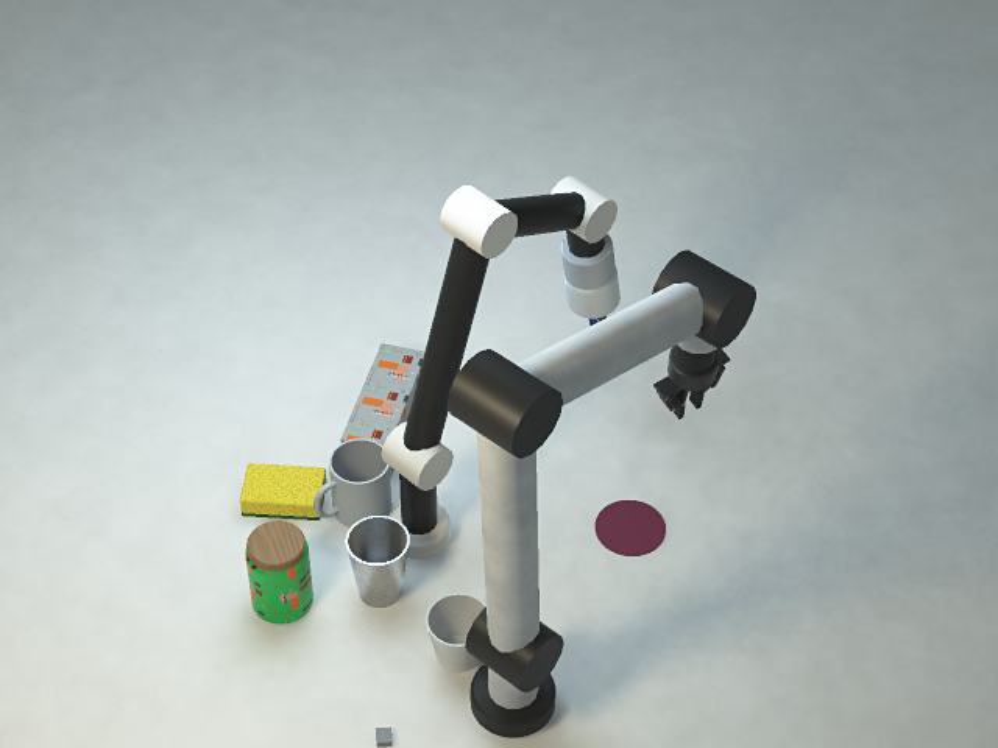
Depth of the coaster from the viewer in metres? 2.66 metres.
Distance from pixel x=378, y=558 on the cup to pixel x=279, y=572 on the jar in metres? 0.17 metres.
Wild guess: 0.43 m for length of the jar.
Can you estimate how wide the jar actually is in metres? 0.08 metres.
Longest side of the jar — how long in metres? 0.14 metres.
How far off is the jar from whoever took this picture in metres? 2.46 metres.
